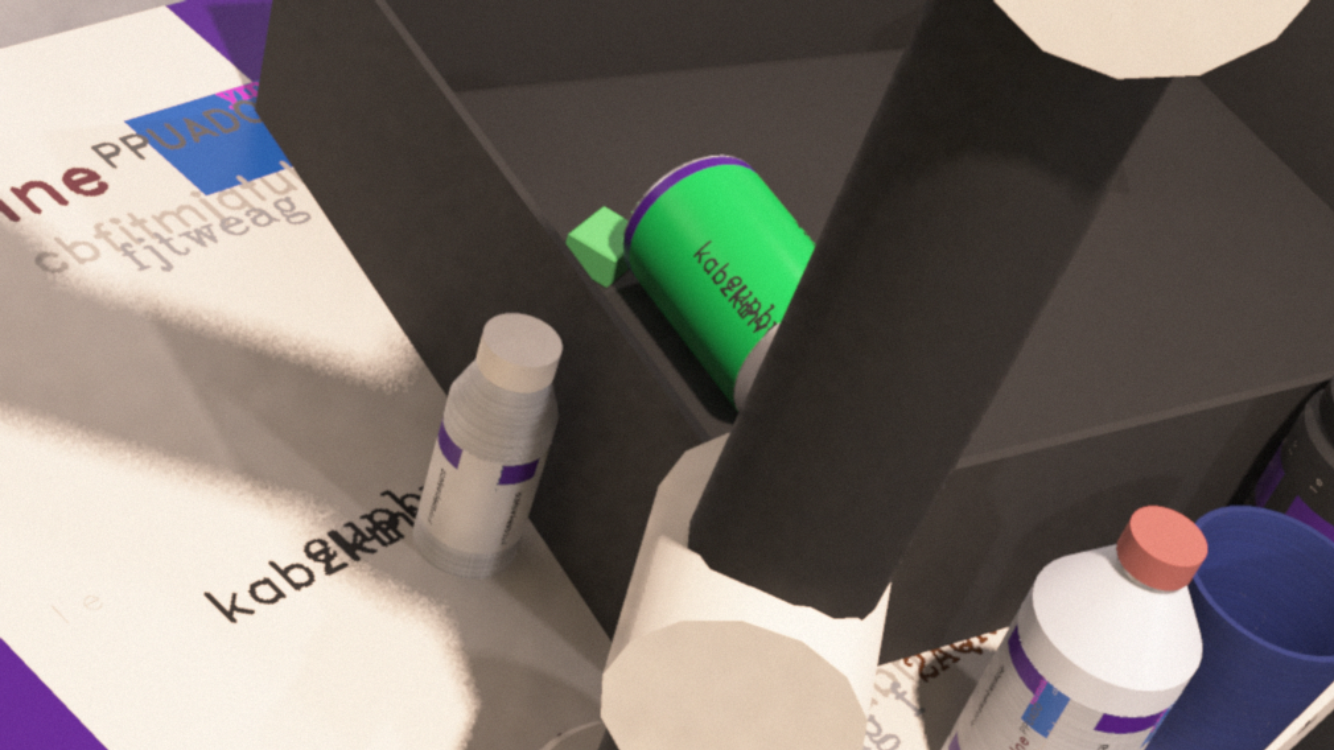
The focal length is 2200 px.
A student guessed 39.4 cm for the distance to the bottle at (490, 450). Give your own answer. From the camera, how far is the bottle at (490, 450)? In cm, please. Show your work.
Real span ≈ 4.2 cm
Edge pixels: (438, 431), (544, 460)
Span in pixels = √((544 - 438)² + (460 - 431)²) = 110 px
Distance from the camera = focal length × real span / span in pixels = 2200 × 4.2 / 110 = 84.0 cm
